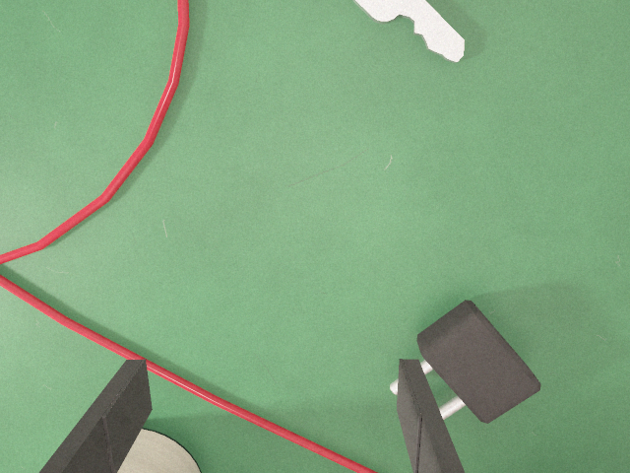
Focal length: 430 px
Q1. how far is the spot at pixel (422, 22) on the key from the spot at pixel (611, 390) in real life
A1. 14.9 cm

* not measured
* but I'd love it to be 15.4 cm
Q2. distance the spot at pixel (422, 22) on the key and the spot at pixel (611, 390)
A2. 14.9 cm

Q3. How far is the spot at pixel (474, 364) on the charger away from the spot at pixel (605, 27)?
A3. 11.4 cm

